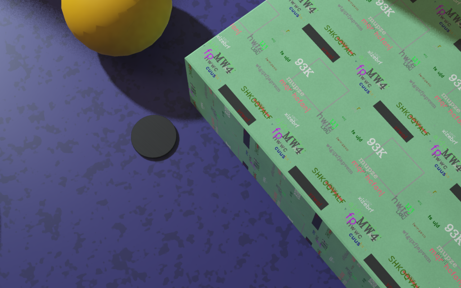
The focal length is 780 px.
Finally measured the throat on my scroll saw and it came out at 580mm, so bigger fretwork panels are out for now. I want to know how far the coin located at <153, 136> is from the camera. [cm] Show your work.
Physical size ≈ 2.5 cm
Endpoints: (130, 136), (176, 136)
Apparent size = 176 - 130 = 46 px
Depth = focal length × physical size / apparent size = 780 × 2.5 / 46 = 42.4 cm
